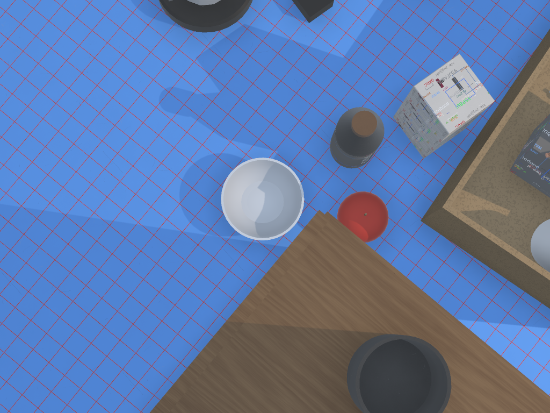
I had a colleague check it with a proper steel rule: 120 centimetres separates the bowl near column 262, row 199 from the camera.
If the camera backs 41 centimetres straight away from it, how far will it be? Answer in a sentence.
That comes to 161 centimetres.
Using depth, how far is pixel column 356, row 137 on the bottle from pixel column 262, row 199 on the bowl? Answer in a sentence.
I get 16.2 centimetres.
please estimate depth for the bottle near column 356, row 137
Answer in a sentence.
The camera is 108.6 centimetres from the bottle near column 356, row 137.
